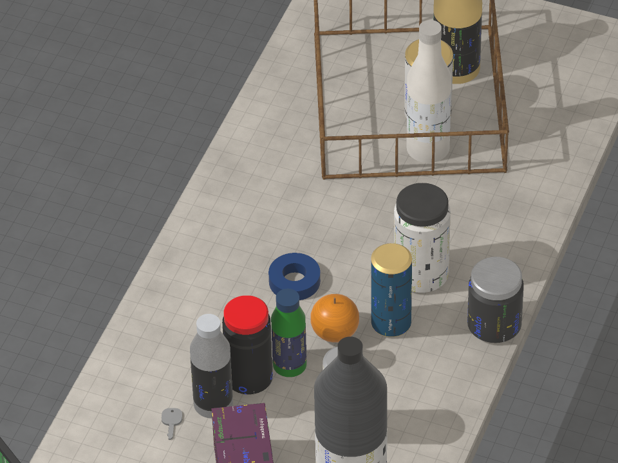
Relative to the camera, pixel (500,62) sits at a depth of 14.1 feet.
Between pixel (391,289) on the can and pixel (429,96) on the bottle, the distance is 1.1 feet.
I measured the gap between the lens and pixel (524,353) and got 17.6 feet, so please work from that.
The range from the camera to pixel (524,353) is 17.6 feet.
